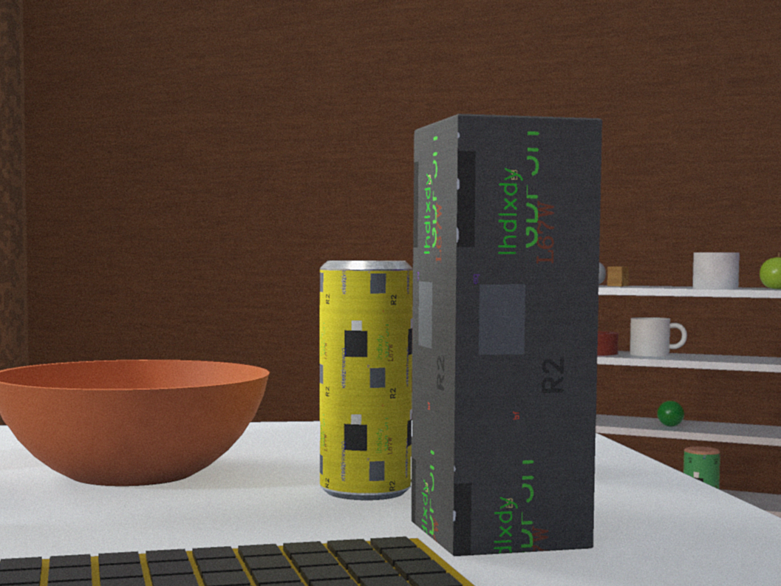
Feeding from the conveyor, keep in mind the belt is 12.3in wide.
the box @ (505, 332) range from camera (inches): 20.2
